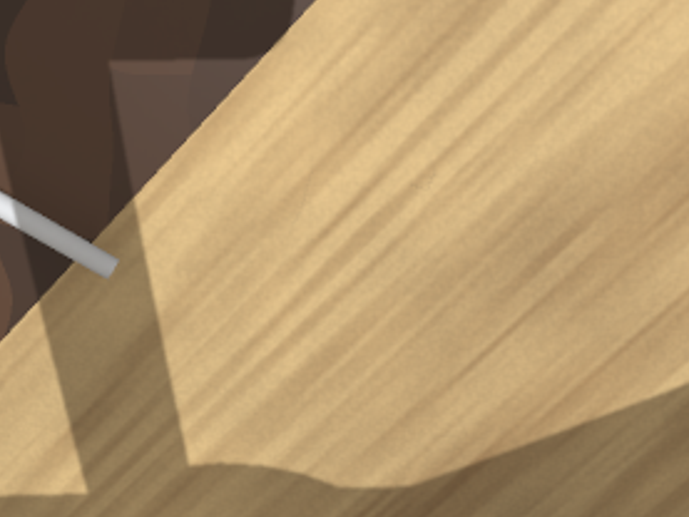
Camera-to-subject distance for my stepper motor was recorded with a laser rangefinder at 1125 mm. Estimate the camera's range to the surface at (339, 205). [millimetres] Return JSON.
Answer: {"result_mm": 170}
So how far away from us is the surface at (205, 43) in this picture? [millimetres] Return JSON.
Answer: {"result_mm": 163}
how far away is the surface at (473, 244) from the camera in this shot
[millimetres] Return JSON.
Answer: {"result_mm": 172}
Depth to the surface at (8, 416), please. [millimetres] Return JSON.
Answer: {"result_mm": 184}
